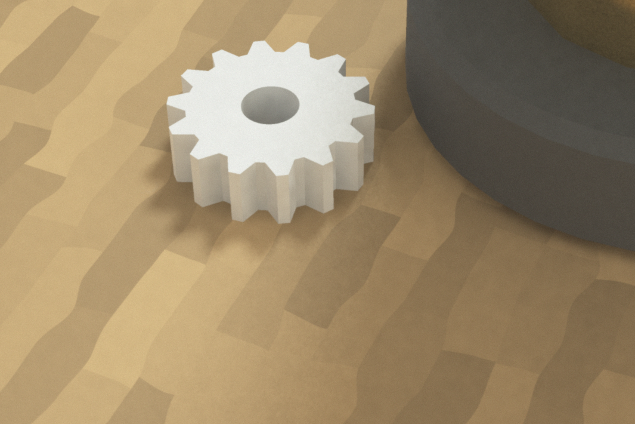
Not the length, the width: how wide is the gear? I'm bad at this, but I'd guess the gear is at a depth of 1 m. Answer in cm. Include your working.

Distance from the camera ~ 39.6 cm
Endpoints: (169, 130), (374, 133)
Size in pixels = sqrt((374 - 169)**2 + (133 - 130)**2) = 205 px
Focal length ~ 1570 px
Actual size = distance from the camera * size in pixels / focal length = 39.6 * 205 / 1570 = 5.2 cm
